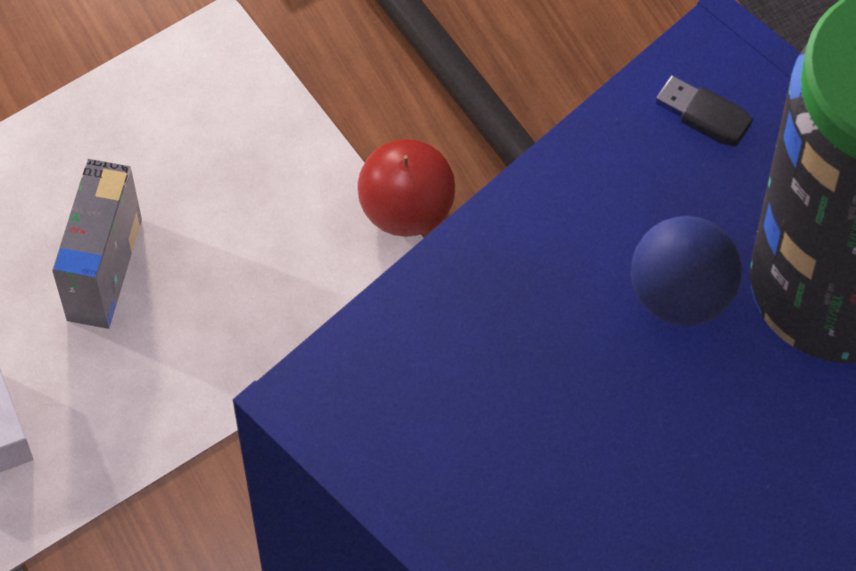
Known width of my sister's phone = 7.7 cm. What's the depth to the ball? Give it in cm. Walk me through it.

Real size ≈ 3.9 cm
Edge pixels: (631, 270), (741, 270)
Size in pixels = 741 - 631 = 110 px
Focal length ≈ 2590 px
Depth = focal length * real size / size in pixels = 2590 * 3.9 / 110 = 91.8 cm
